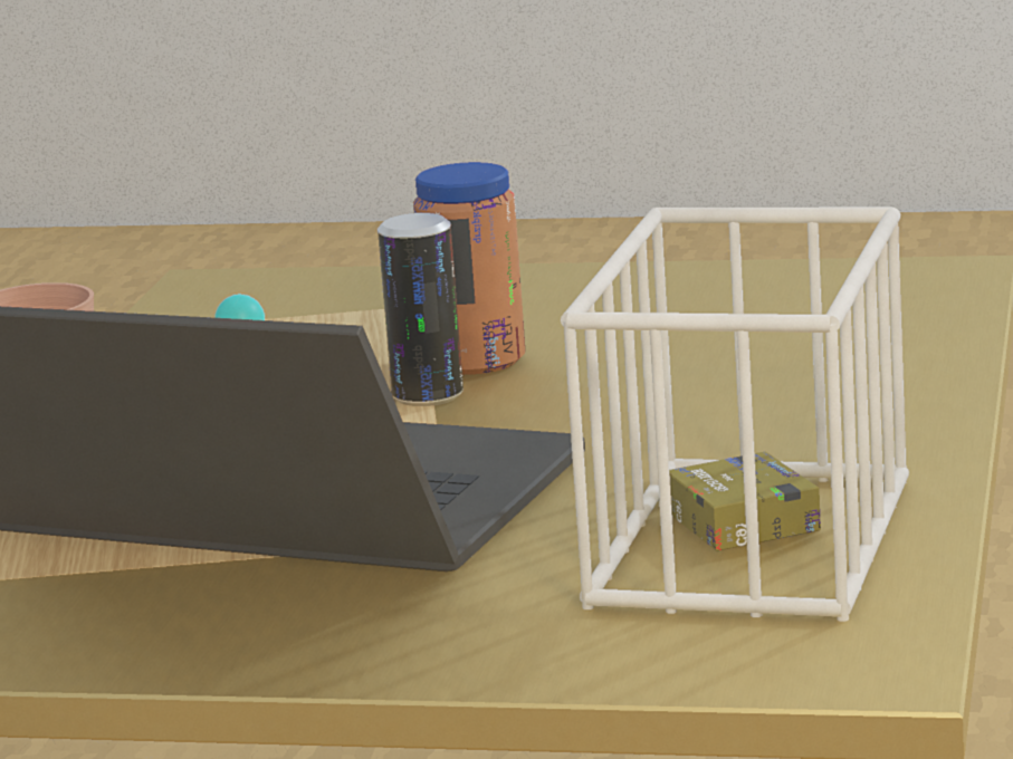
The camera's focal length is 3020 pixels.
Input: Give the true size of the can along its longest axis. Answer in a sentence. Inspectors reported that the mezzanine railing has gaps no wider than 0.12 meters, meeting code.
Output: The longest visible dimension of the can is 0.14 meters.
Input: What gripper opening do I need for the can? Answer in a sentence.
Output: The true width of the can is 0.05 meters.
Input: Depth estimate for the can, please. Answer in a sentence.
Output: The scene depth at the can is 2.18 meters.
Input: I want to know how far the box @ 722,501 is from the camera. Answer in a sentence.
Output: In camera coordinates, the box @ 722,501 has a depth of 1.88 meters.
